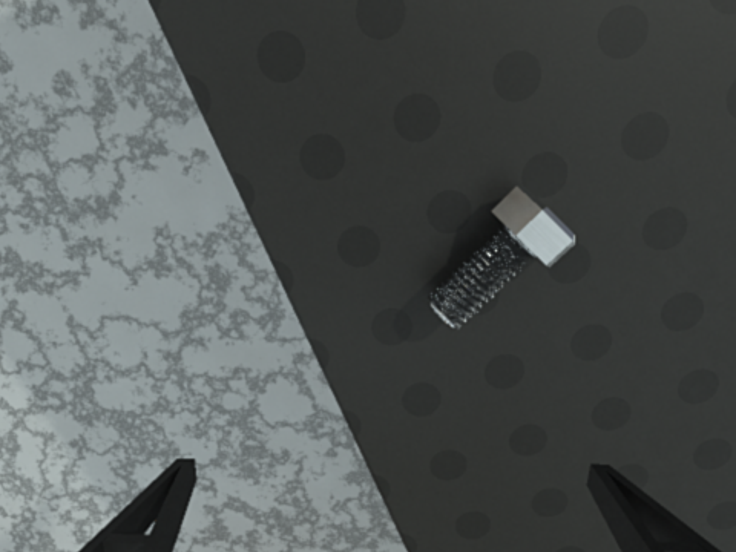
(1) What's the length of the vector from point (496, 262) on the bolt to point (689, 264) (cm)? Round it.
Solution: Roughly 8 centimeters.
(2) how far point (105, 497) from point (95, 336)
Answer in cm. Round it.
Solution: Roughly 33 centimeters.
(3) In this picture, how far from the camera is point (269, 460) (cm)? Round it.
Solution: Roughly 108 centimeters.
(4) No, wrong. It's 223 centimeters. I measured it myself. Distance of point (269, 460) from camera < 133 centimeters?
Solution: No.
